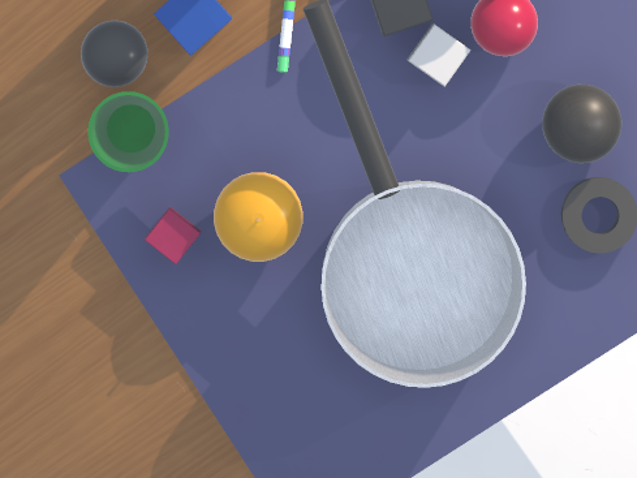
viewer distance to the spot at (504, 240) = 3.29 meters
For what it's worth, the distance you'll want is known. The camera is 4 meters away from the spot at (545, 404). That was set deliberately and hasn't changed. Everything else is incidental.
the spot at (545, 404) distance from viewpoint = 4 meters
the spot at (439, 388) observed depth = 3.34 meters
